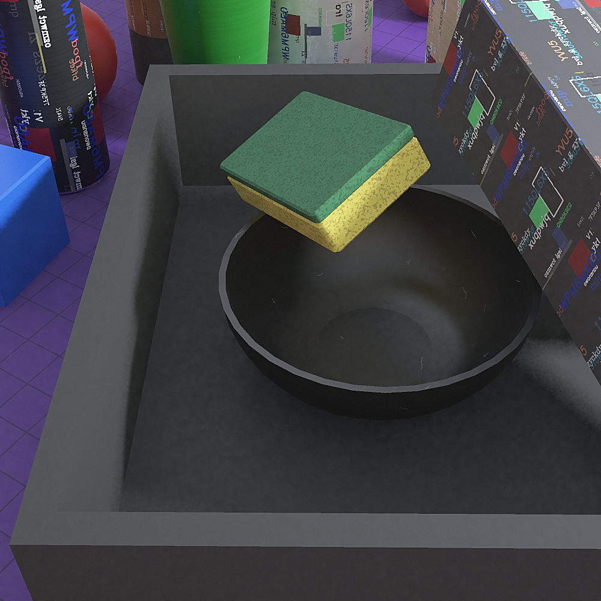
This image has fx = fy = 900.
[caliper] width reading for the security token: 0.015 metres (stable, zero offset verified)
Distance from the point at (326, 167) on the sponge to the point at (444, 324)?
0.103 metres.
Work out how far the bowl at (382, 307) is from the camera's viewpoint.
0.447 metres.
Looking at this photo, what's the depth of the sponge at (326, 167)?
0.385 metres.
